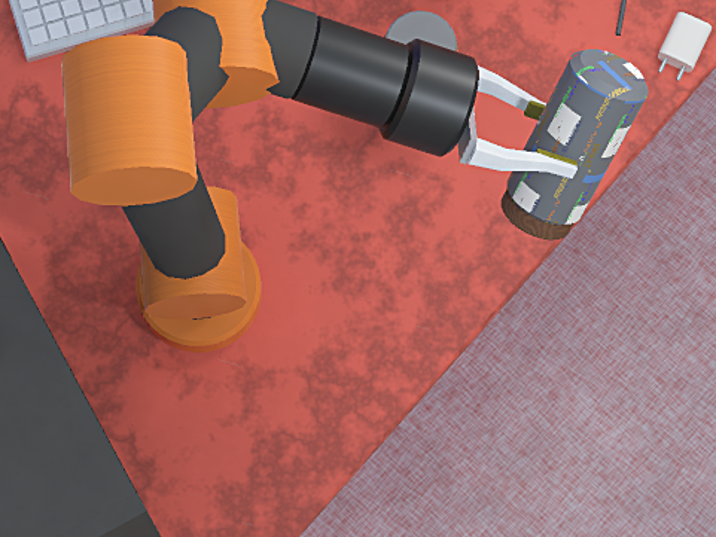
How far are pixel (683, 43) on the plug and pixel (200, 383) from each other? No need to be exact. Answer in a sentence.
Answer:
It comes to 0.6 m.
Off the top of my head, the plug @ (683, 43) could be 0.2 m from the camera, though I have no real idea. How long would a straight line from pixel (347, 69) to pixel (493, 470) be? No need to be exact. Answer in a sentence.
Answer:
I'd say 1.3 m.
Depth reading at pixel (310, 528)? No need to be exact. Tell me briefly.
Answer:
Roughly 2.7 m.
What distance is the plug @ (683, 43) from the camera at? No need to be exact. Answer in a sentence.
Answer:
I'd estimate 2 m.
